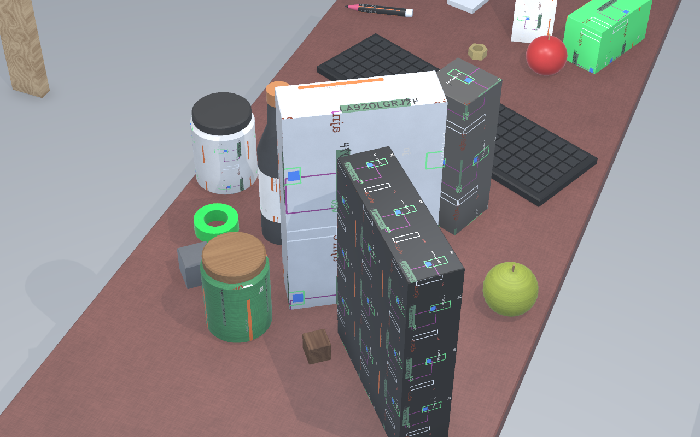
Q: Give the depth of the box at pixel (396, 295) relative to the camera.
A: 1.166 meters.
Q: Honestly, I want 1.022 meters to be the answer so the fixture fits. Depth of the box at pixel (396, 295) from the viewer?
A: 1.166 meters.
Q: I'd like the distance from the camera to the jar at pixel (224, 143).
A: 1.56 meters.
